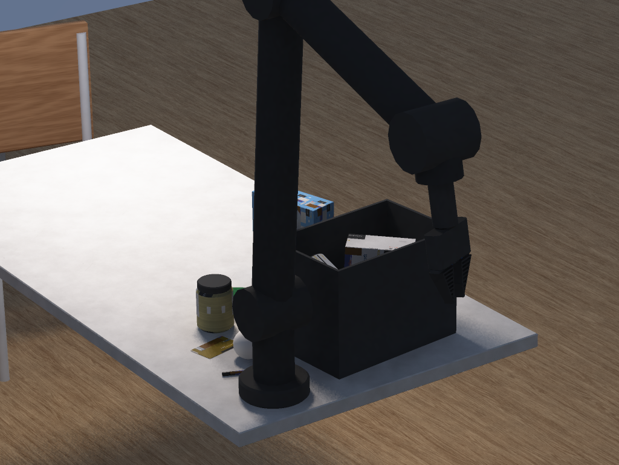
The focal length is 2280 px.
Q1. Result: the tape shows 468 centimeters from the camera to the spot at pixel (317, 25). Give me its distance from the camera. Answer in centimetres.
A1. 468 centimeters

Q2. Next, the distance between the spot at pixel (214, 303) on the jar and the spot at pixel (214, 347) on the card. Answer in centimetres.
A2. 11 centimeters

